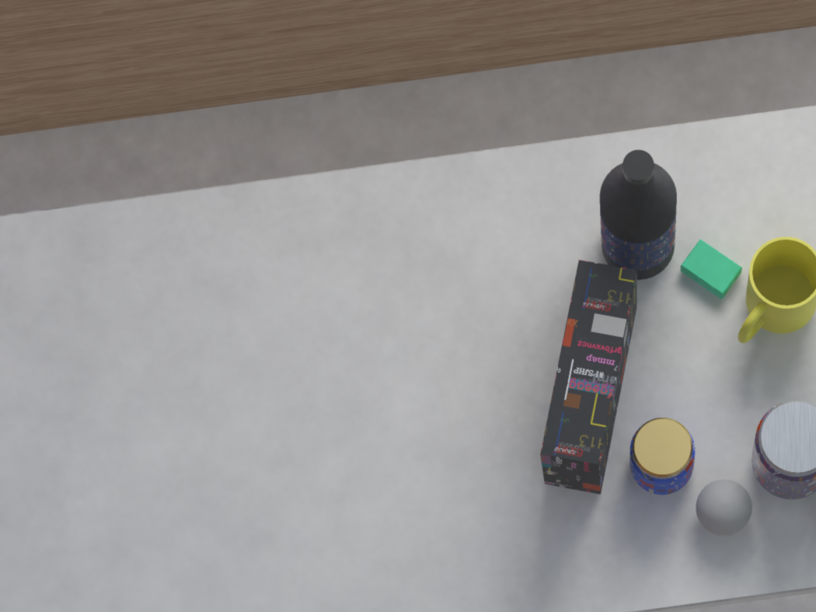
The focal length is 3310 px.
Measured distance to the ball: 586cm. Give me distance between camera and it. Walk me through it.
Distance ≈ 586.0 cm (your figure)
No estimate is needed, so the answer is 586.0 cm.
